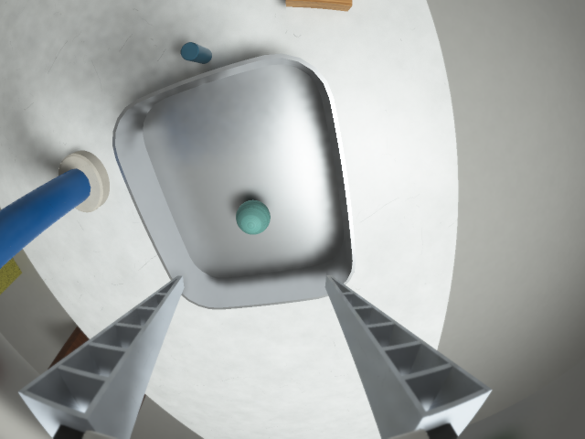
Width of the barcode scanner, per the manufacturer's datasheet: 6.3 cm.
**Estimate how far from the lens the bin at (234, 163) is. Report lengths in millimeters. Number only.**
298

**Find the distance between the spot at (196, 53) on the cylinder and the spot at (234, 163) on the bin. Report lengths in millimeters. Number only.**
131

